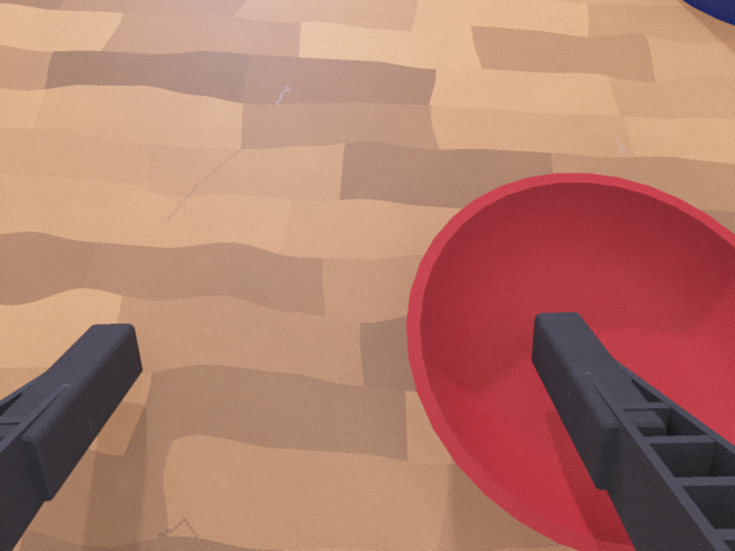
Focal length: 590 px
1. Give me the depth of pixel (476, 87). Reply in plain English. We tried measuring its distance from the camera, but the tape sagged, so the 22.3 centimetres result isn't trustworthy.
Close to 18.6 centimetres.
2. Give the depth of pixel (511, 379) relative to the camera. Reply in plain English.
About 13.8 centimetres.
